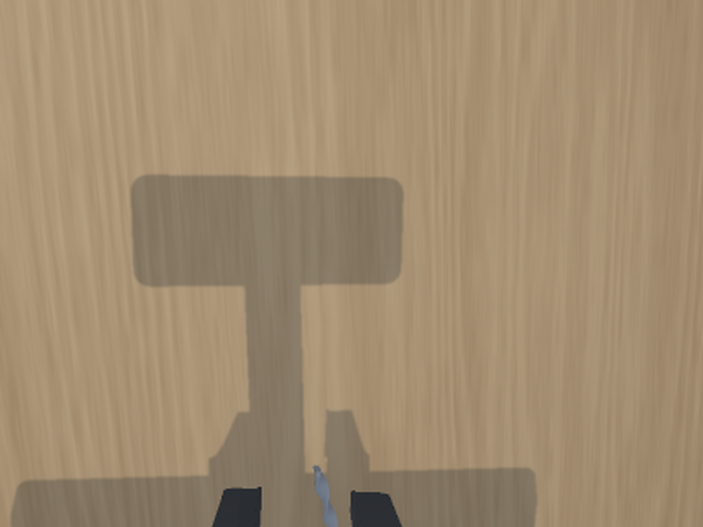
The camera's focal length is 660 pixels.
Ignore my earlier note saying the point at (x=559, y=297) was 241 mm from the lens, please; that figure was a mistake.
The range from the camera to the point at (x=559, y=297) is 229 mm.
